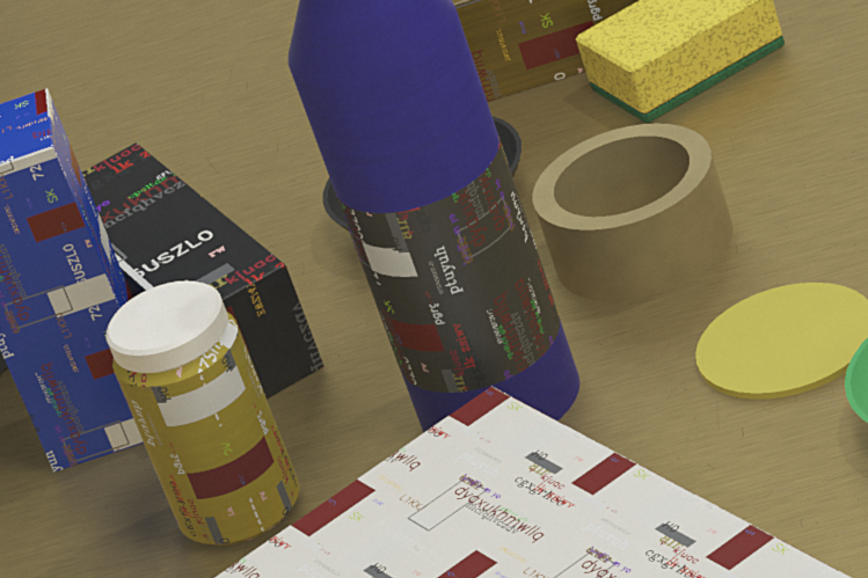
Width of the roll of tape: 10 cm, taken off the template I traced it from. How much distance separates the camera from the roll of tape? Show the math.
Physical span ≈ 10.0 cm, as given
Edge pixels: (546, 241), (719, 183)
Span in pixels = √((719 - 546)² + (241 - 183)²) = 182 px
Focal length ≈ 3820 px
Depth = focal length × physical span / span in pixels = 3820 × 10.0 / 182 = 209.9 cm
